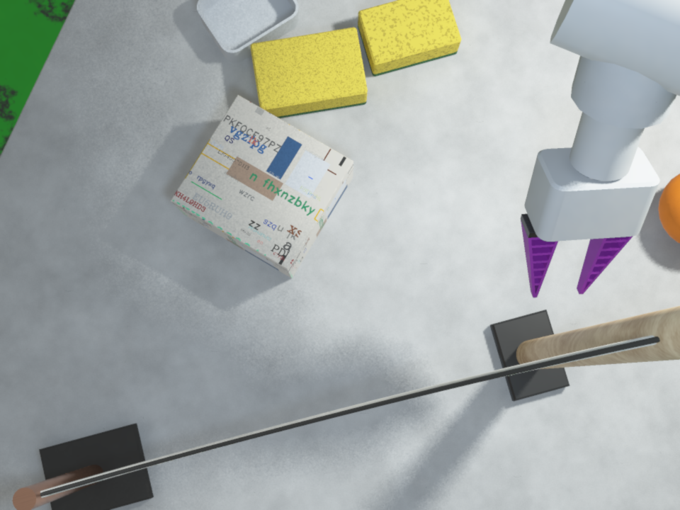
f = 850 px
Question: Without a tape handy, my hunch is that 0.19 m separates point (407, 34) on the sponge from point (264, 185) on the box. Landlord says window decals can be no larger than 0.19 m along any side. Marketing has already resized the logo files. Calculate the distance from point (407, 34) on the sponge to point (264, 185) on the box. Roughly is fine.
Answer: Around 0.23 m, point to point.

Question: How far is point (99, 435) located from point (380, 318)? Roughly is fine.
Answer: It's about 0.31 m.

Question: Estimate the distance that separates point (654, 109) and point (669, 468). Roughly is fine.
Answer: ~0.46 m

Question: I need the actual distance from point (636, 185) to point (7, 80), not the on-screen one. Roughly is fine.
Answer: Roughly 1.33 m in a straight line.

